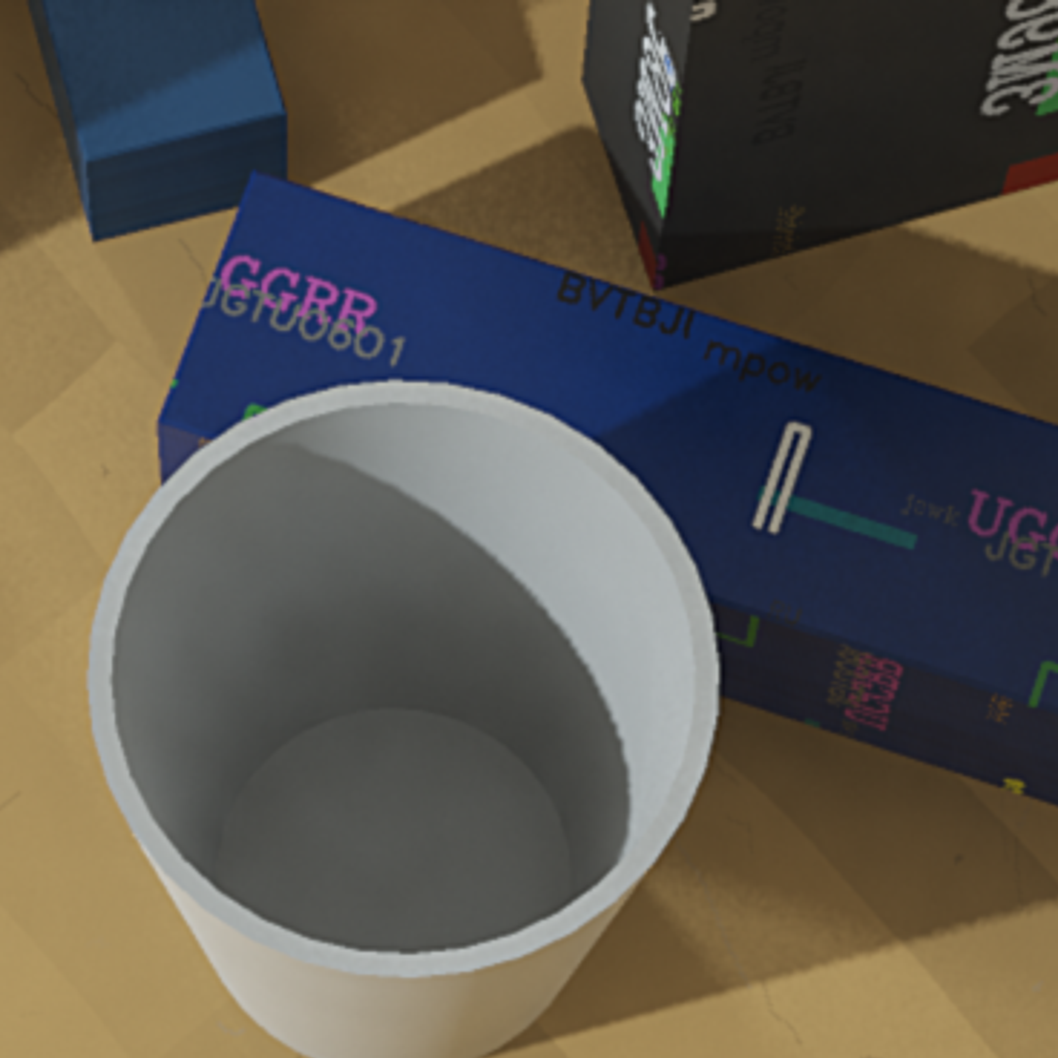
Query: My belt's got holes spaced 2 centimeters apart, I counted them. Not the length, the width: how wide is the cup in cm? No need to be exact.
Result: 8 centimeters
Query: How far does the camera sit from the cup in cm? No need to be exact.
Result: 84 centimeters
